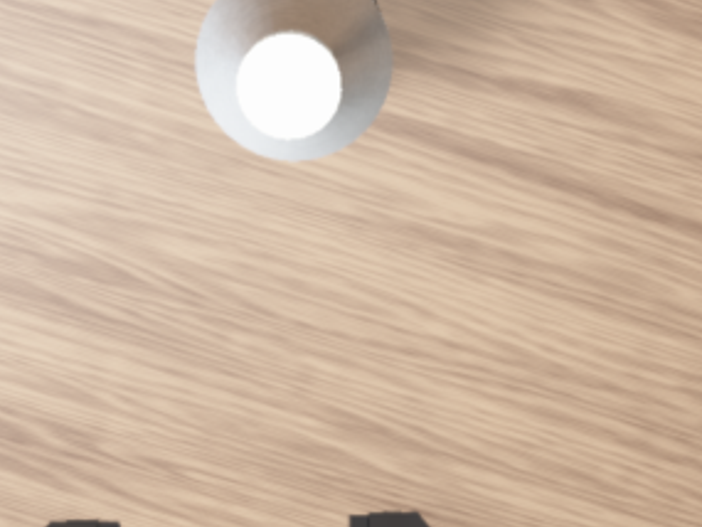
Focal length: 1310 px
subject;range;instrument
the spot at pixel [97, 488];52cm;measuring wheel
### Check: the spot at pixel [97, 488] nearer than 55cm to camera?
Yes

